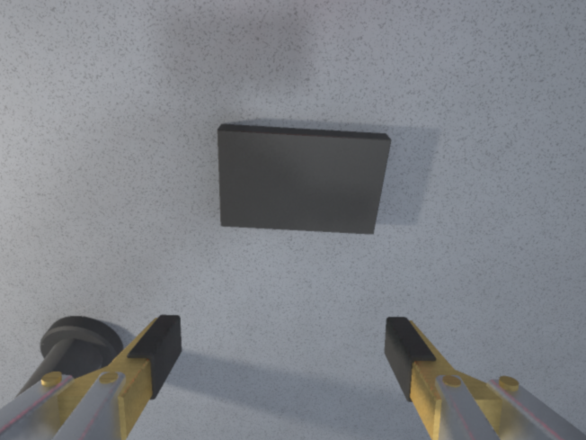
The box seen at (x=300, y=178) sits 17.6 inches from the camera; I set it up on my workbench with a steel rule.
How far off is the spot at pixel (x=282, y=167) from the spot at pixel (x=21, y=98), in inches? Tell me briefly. I get 12.6 inches.
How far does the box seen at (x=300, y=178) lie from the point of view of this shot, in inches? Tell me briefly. The depth is 17.6 inches.
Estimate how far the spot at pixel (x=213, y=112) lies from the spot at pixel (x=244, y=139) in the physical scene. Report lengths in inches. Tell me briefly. Straight line: 2.2 inches.
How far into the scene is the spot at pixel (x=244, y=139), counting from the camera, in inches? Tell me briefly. The depth is 16.7 inches.
